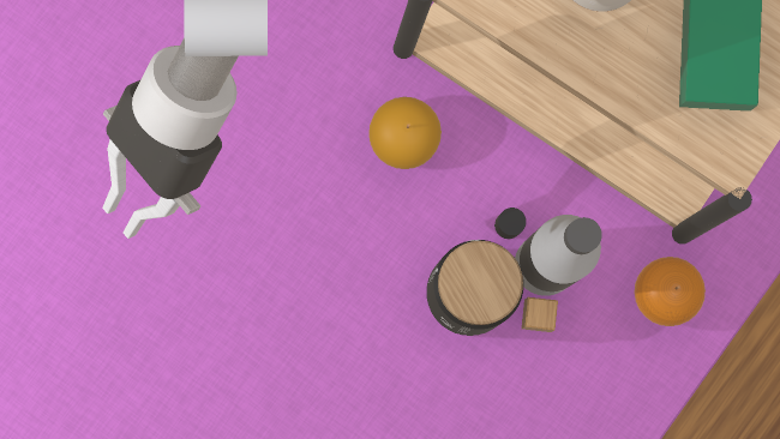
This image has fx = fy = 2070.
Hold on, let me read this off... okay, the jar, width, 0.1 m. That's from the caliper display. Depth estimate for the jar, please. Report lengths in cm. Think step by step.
Real span = 10.0 cm (as stated)
Endpoints: (440, 323), (510, 253)
Apparent span = √((510 − 440)² + (323 − 253)²) = 99 px
Distance from the camera = focal length × real span / apparent span = 2070 × 10.0 / 99 = 209.1 cm
